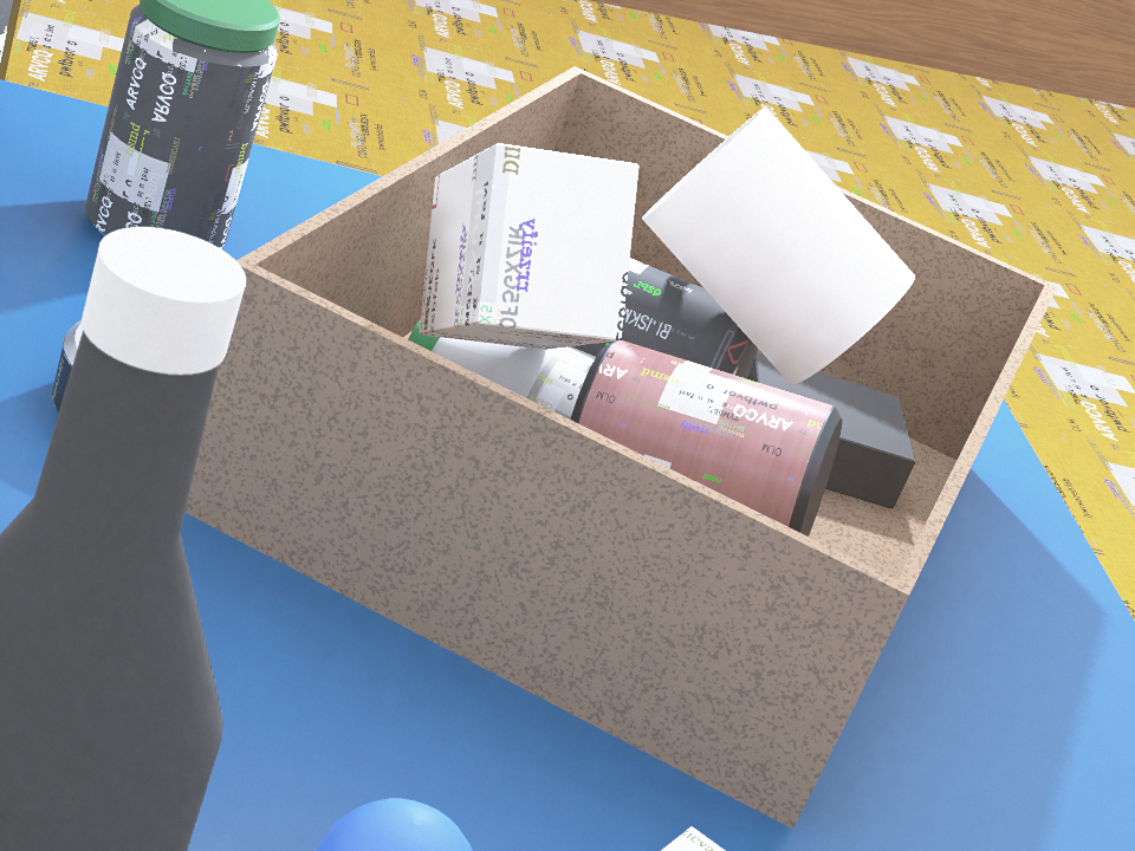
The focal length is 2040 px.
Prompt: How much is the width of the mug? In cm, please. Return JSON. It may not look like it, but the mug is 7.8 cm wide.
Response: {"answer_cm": 7.8}

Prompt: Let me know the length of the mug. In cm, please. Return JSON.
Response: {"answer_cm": 11.1}

